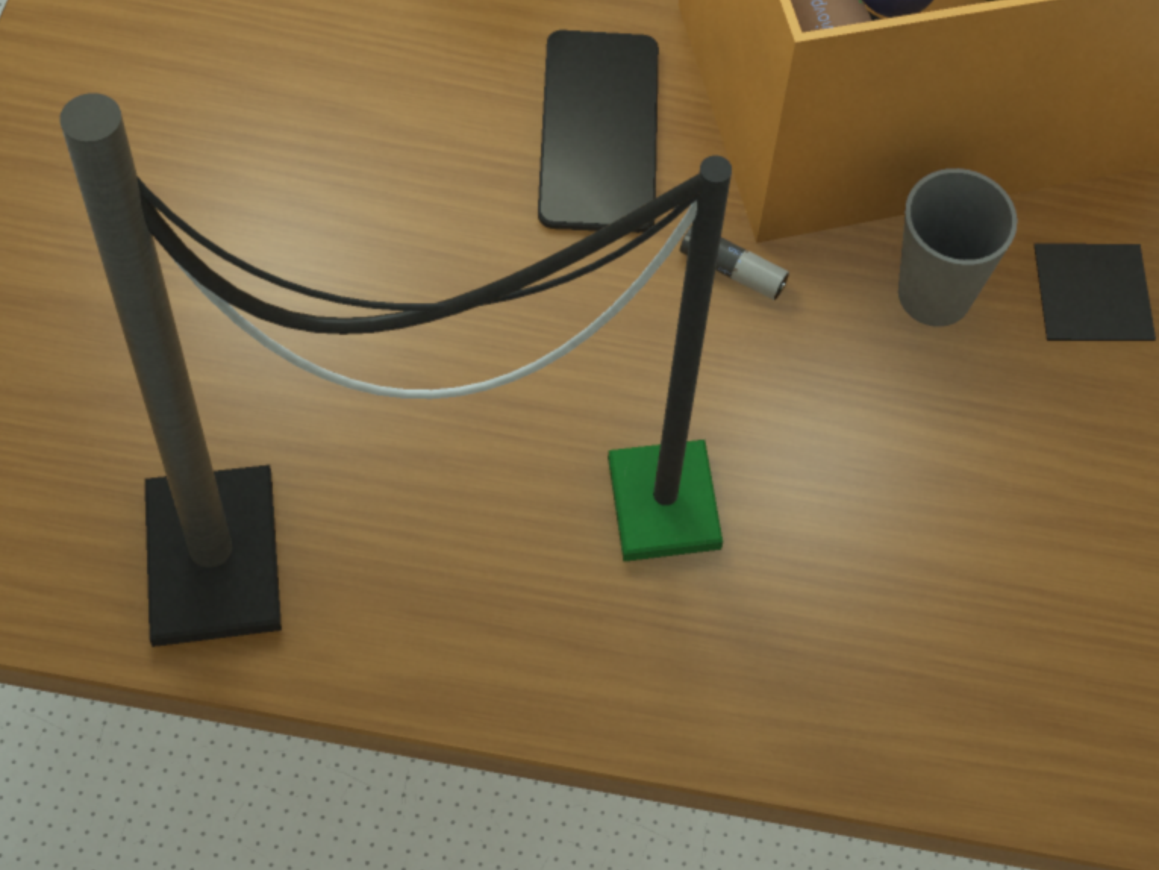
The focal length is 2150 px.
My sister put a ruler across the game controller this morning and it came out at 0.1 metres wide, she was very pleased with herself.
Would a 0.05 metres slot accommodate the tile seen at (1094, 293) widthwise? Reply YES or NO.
NO
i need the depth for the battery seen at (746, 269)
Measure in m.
1.38 metres.
